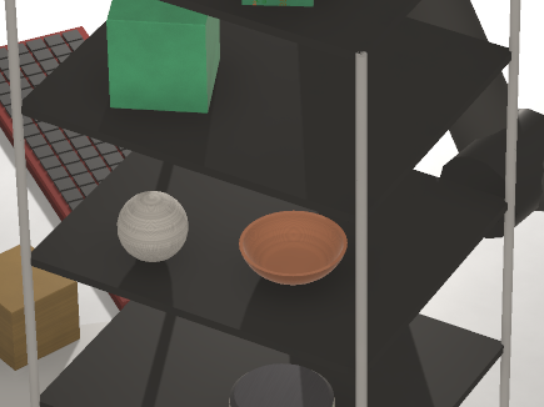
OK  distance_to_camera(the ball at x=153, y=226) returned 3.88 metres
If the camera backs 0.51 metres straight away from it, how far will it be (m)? 4.39
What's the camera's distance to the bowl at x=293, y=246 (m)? 3.93
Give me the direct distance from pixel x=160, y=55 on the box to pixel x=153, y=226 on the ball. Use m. 0.19
